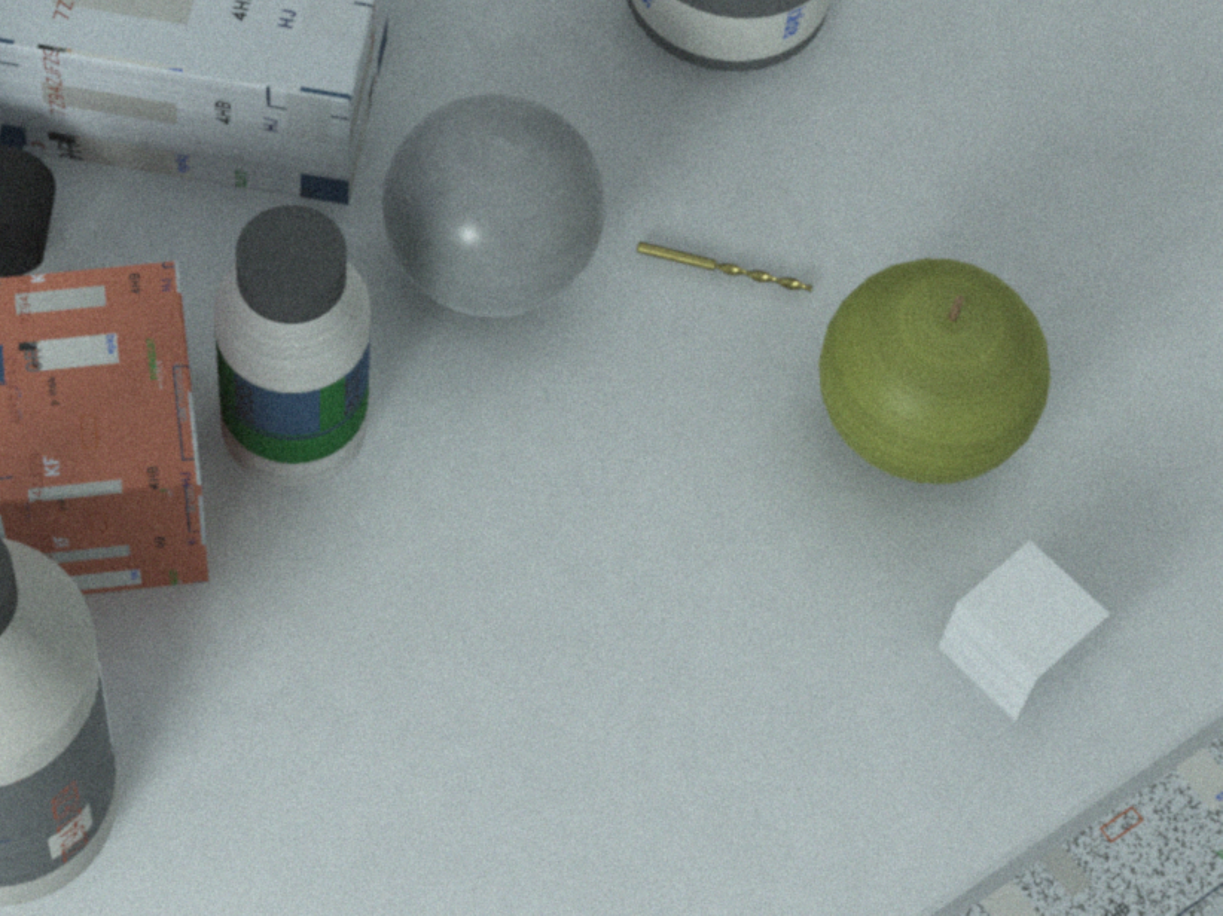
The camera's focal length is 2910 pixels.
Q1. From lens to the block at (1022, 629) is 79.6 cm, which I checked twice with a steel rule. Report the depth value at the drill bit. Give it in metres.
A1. 0.889 metres

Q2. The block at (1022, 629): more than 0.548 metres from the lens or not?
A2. yes

